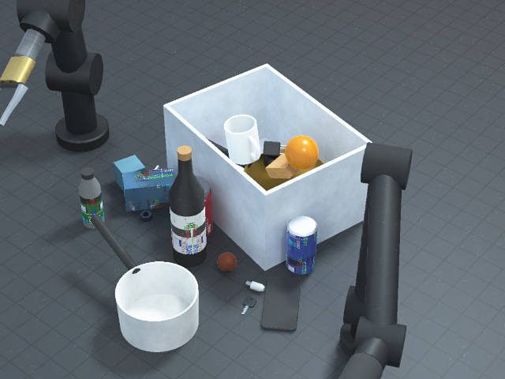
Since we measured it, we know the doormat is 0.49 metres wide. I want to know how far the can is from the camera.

2.24 metres

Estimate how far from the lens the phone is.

2.22 metres

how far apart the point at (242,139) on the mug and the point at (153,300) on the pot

0.41 metres

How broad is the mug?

0.07 metres

